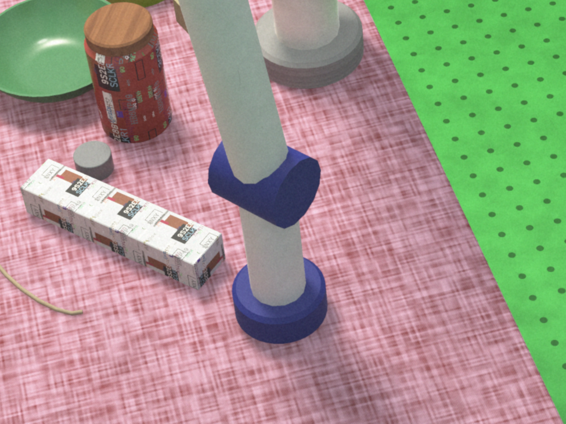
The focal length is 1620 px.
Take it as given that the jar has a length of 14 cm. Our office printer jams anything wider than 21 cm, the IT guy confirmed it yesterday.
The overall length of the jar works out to 14 cm.
